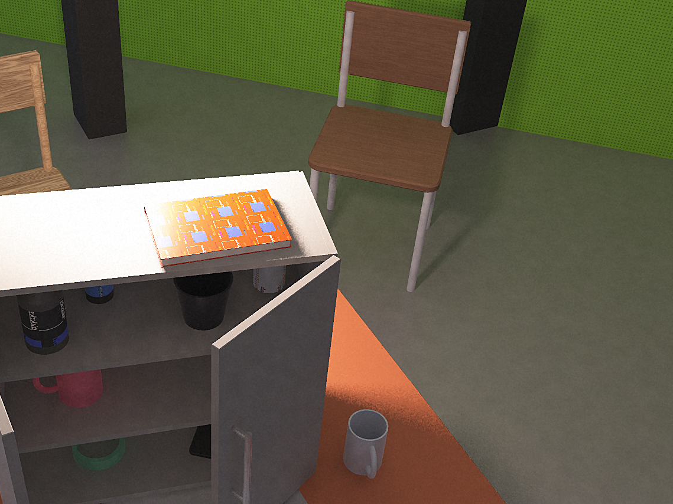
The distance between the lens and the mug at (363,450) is 158 centimetres.
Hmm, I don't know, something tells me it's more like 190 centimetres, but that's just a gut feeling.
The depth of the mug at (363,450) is 158 centimetres.
